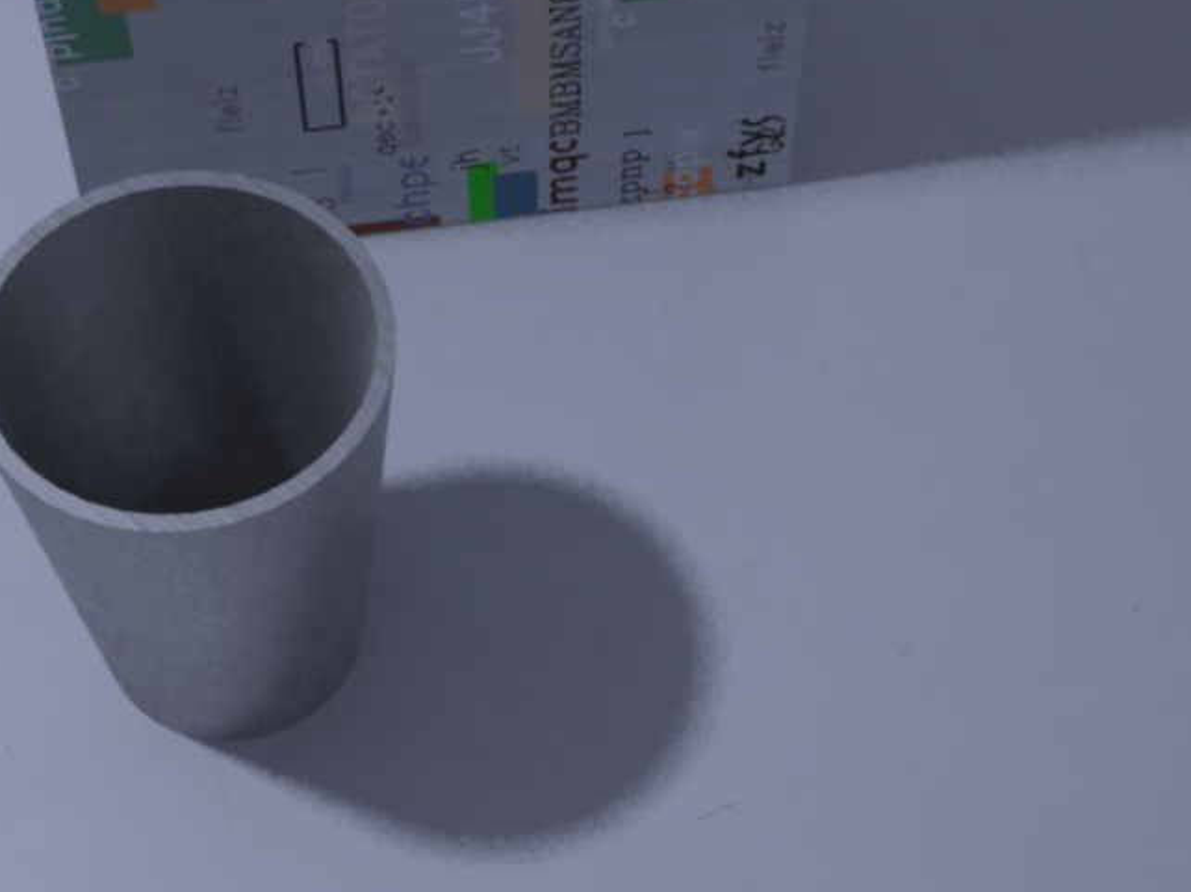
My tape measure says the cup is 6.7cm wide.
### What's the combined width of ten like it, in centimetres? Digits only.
67

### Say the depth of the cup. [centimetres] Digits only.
53.5

